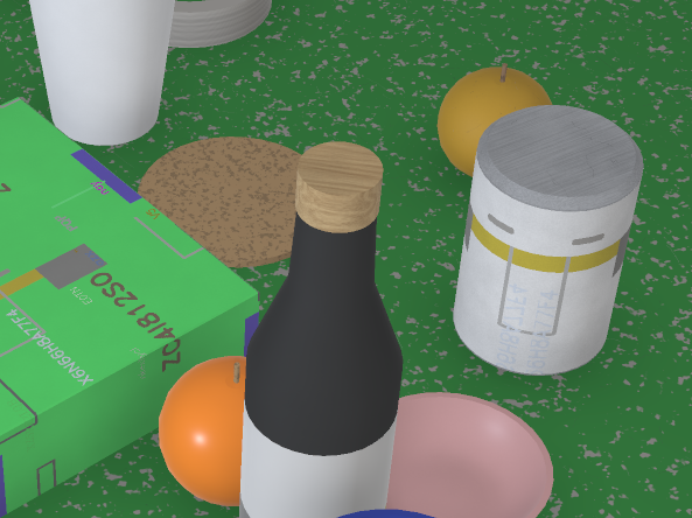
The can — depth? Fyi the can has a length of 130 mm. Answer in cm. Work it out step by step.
Real size = 13.0 cm (from the question)
Edges: (517, 372), (570, 106)
Size in the image = sqrt((570 - 517)^2 + (372 - 106)^2) = 271 px
Focal length: about 2030 px
Distance from the camera = focal length * real size / size in the image = 2030 * 13.0 / 271 = 97.4 cm
